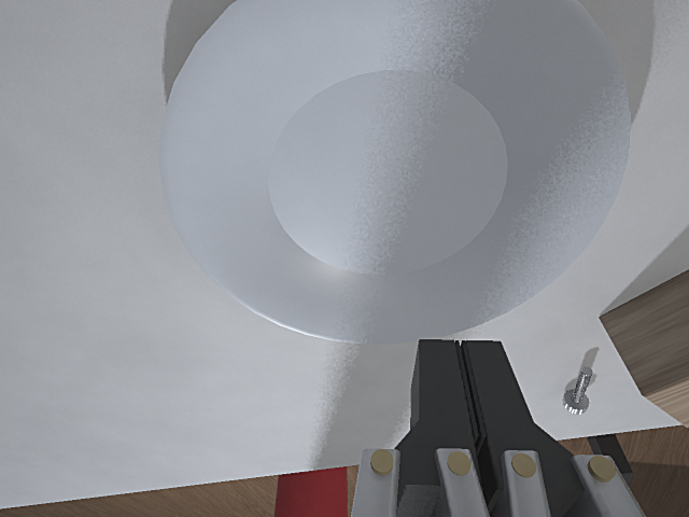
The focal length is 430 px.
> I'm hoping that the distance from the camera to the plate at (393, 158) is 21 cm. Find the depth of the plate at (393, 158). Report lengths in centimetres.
16
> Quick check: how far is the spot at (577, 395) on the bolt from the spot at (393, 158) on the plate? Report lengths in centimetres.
19.9
